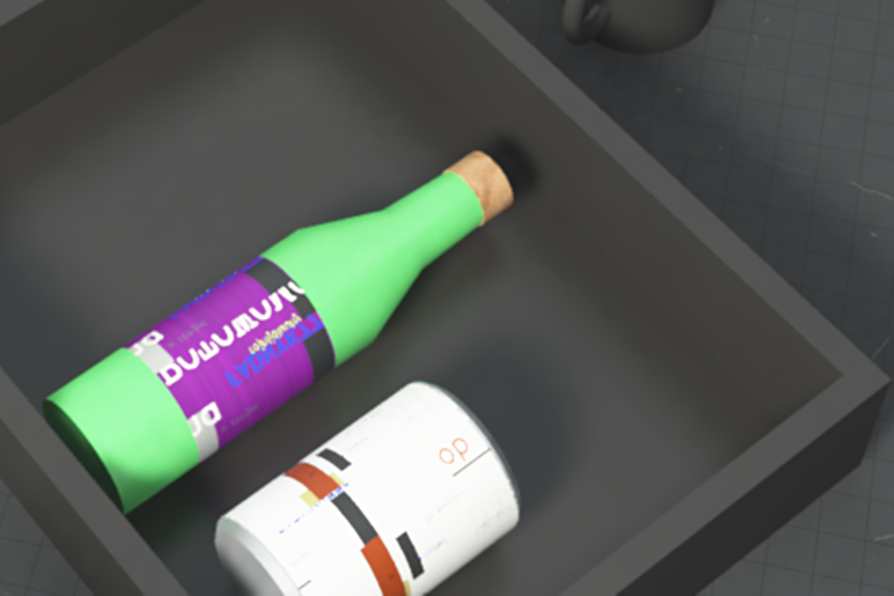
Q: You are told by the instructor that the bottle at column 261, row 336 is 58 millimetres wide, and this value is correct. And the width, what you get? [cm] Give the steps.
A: True size ≈ 5.8 cm (as stated)
There's nothing to calculate: the width is 5.8 cm.
